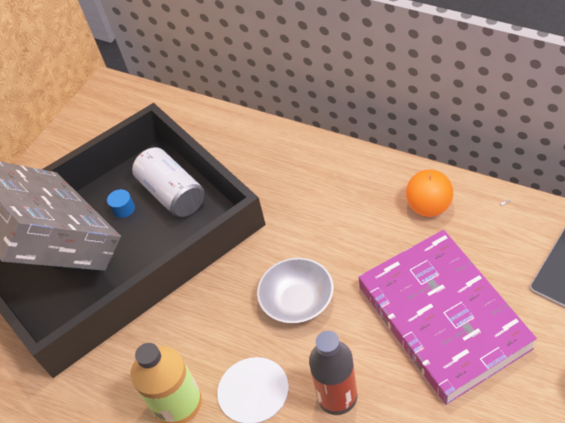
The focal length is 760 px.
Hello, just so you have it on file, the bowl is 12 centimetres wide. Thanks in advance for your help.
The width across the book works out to 17.2 centimetres.
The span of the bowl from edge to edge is 12 centimetres.
